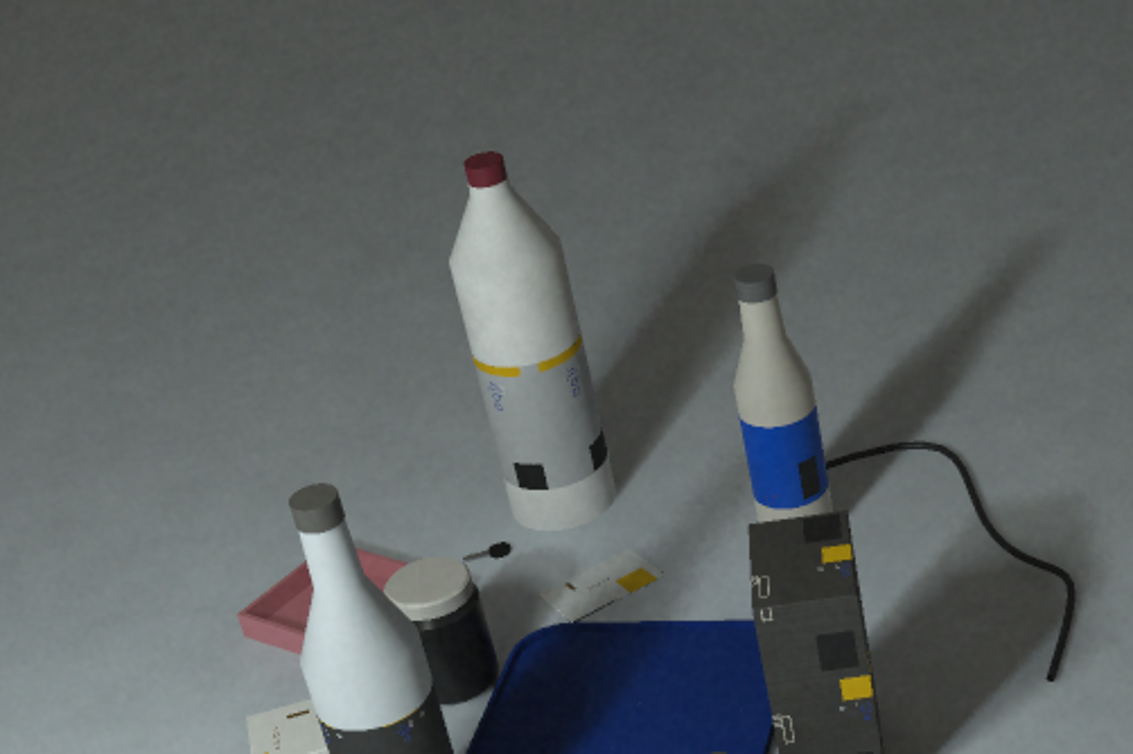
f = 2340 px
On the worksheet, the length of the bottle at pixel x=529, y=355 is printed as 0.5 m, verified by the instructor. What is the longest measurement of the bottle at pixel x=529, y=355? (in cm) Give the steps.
True size = 50.0 cm, as given
Answer: 50.0 cm
